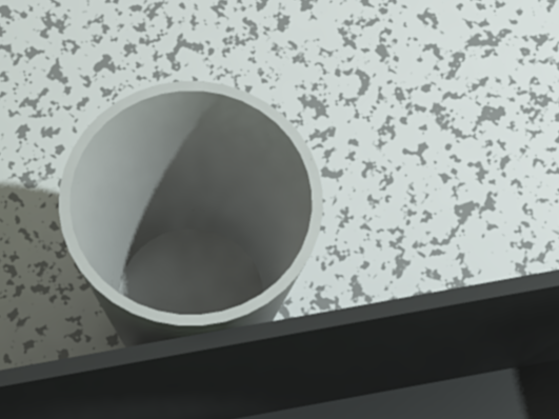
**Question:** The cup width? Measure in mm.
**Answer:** 72

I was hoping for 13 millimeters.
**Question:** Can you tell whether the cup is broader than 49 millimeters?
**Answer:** yes

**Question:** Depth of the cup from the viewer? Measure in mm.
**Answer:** 633

